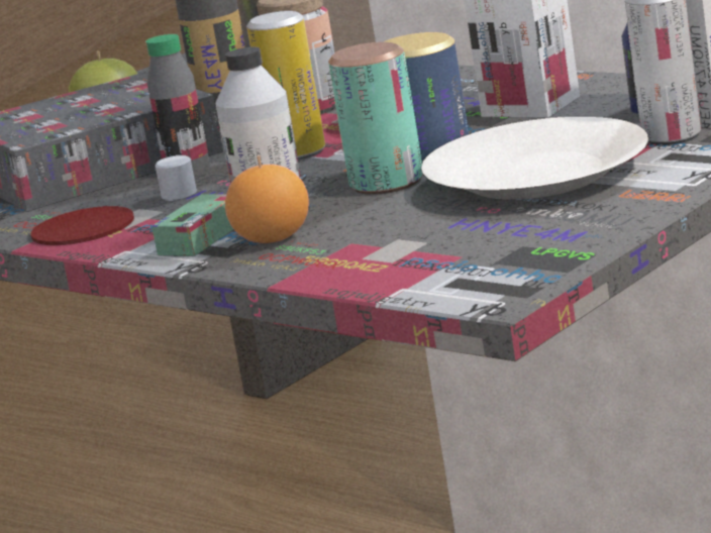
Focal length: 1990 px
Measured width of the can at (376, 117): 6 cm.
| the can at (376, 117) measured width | 6 cm |
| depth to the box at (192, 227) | 152 cm |
